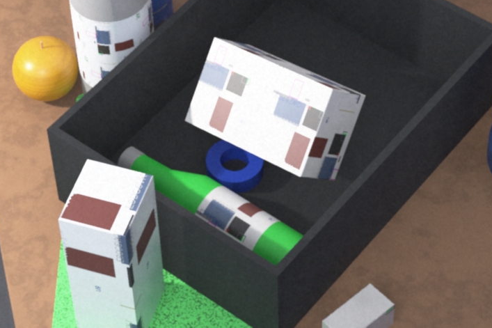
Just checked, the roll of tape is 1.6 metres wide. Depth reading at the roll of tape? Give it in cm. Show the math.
1.6 metres can't be right, so I'll go by the picture.
True size ≈ 6.4 cm
Opposite edges: (207, 155), (259, 180)
Size in the image = sqrt((259 - 207)^2 + (180 - 155)^2) = 58 px
Focal length ≈ 1670 px
Distance from the camera = focal length * true size / size in the image = 1670 * 6.4 / 58 = 184.3 cm
